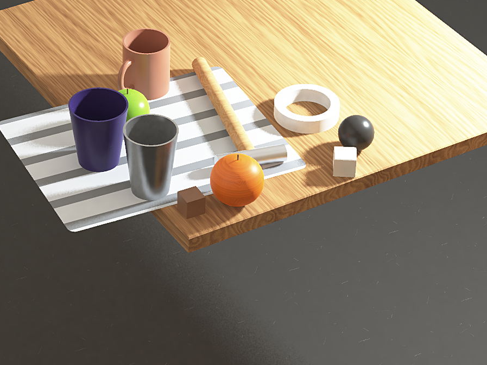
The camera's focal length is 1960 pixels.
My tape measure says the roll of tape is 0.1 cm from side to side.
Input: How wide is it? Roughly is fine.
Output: I think there's been a mix-up: it looks like 0.1 metres, not 0.1 cm.
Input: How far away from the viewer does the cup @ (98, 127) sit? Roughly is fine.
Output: 3 metres
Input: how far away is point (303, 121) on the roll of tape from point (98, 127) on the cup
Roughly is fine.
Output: 0.3 metres
